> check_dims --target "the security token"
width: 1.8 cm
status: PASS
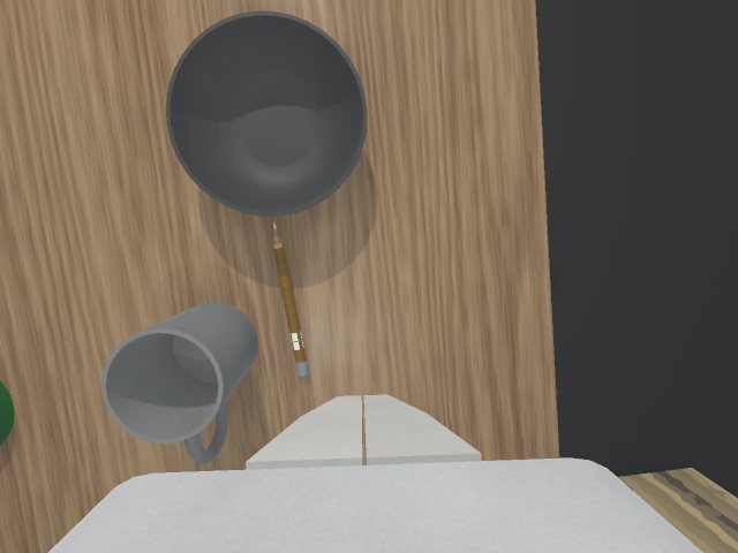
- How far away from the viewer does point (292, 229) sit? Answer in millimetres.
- About 363 millimetres.
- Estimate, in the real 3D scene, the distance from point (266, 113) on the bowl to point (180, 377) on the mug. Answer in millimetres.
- About 237 millimetres.
